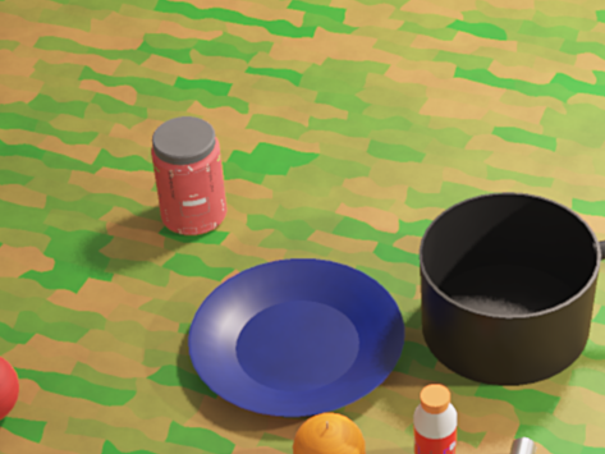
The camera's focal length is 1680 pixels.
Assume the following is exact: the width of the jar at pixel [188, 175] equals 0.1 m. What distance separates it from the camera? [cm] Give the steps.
True size ≈ 10.0 cm, as given
Edges: (155, 180), (222, 170)
Size in pixels = √((222 − 155)² + (180 − 170)²) = 68 px
Distance = focal length × true size ÷ size in pixels = 1680 × 10.0 ÷ 68 = 247.1 cm
